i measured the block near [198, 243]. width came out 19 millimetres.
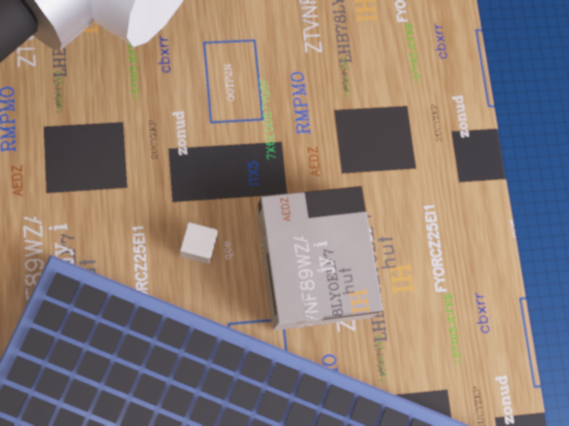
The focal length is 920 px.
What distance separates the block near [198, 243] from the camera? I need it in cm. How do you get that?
Physical size = 1.9 cm, as given
Endpoints: (184, 239), (212, 247)
Size in pixels = sqrt((212 - 184)**2 + (247 - 239)**2) = 29 px
Depth = focal length * physical size / size in pixels = 920 * 1.9 / 29 = 60.3 cm
